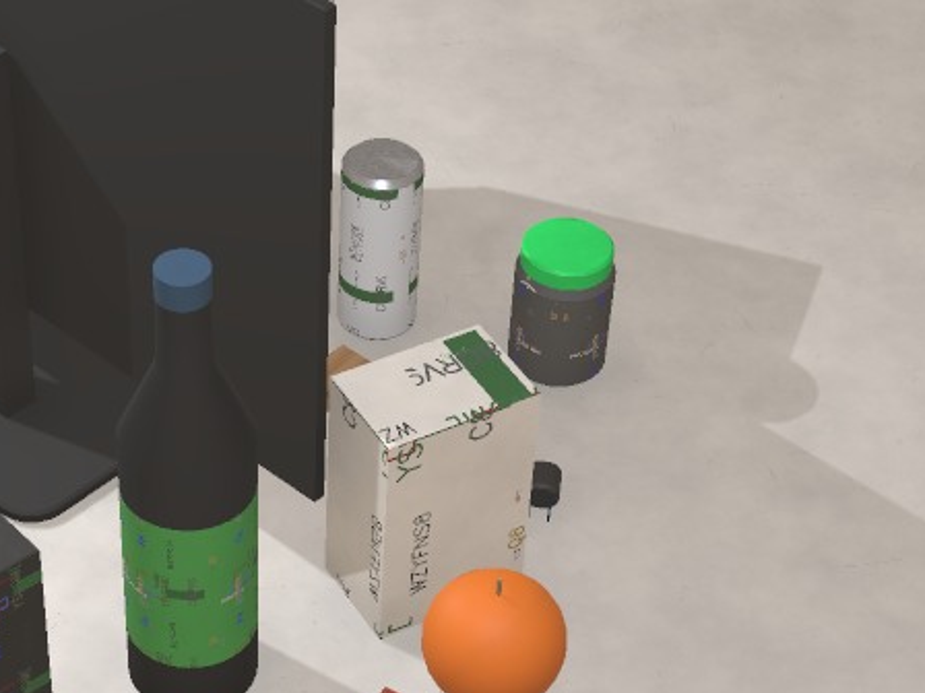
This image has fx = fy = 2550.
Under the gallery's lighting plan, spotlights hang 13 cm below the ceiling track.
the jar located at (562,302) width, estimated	6 cm
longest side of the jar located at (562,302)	11 cm
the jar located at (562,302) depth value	162 cm
